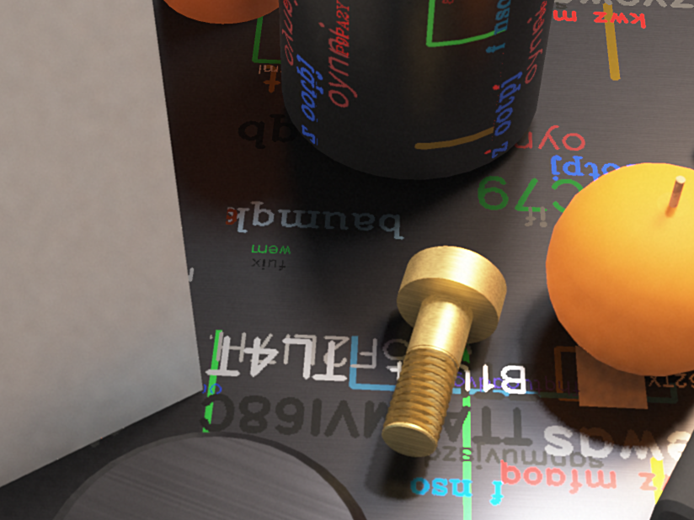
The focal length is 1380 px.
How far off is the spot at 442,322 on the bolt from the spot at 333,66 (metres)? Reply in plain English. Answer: About 0.088m.
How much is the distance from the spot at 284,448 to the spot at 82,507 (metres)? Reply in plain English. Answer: The distance is about 0.052m.
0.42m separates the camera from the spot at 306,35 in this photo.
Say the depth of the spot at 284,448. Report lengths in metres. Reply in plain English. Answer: It's 0.351m away.
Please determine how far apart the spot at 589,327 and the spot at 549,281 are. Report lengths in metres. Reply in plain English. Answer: Straight line: 0.02m.
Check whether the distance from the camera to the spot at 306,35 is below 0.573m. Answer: yes
